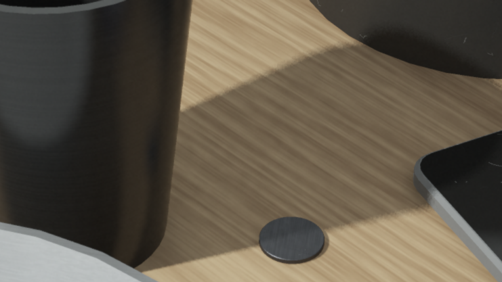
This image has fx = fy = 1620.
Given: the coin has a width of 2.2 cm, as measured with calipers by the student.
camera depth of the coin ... 54.6 cm
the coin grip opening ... 2.2 cm
